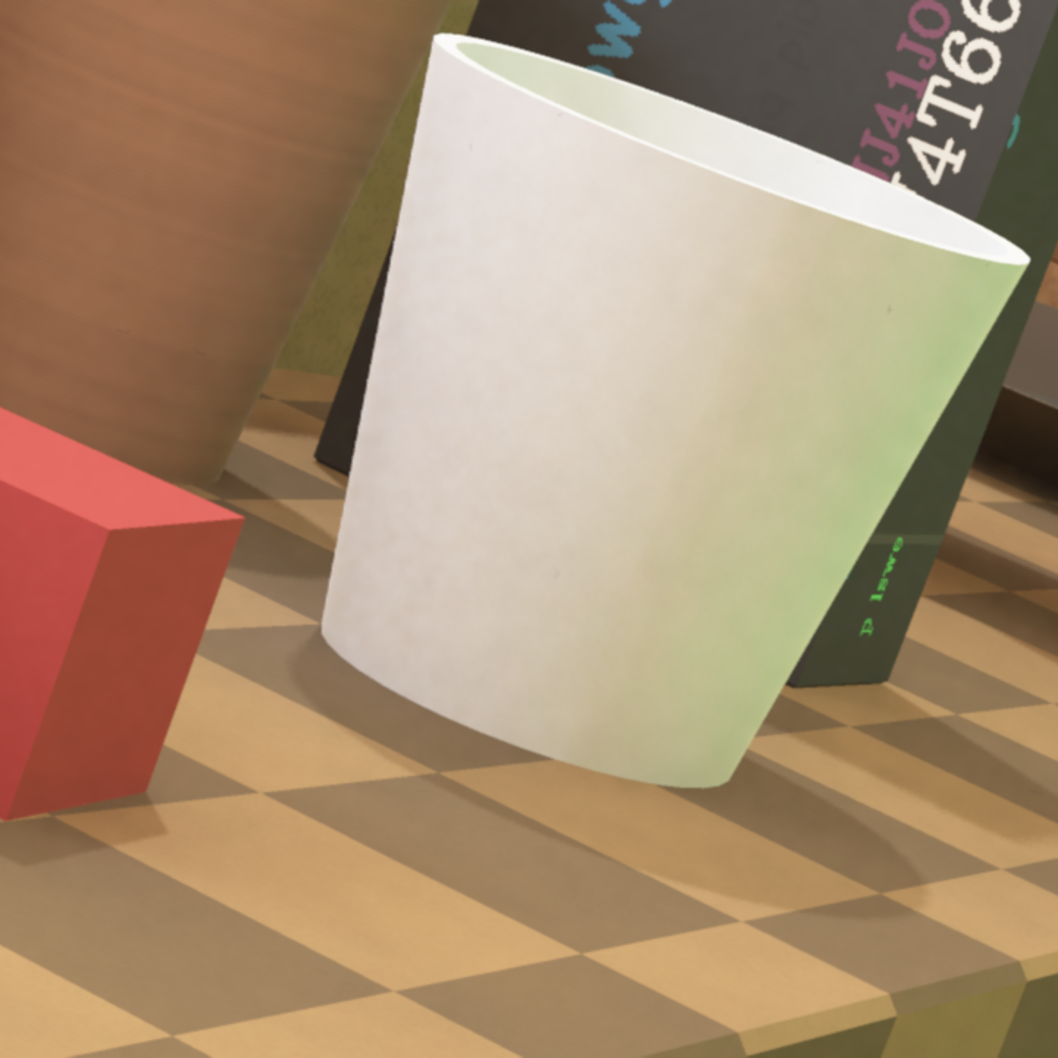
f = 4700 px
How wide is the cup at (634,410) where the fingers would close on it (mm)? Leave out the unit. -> 72
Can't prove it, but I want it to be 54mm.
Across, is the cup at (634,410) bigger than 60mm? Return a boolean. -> true
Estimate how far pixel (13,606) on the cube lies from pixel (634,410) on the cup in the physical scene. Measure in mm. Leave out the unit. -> 127
